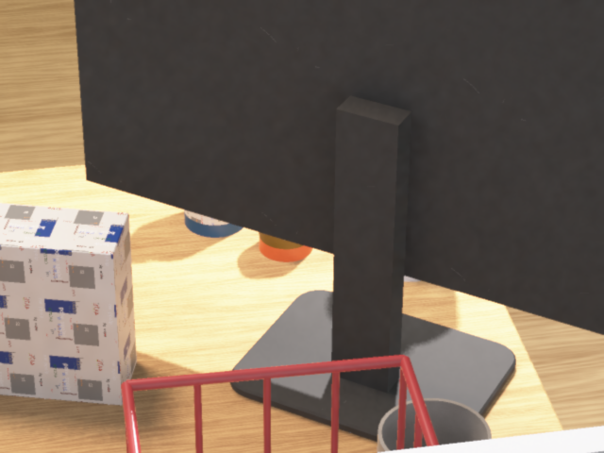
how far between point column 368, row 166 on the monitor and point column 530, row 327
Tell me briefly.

roughly 1.75 m

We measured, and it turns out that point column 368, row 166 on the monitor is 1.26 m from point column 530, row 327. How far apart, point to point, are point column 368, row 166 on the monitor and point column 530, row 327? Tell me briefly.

1.26 m

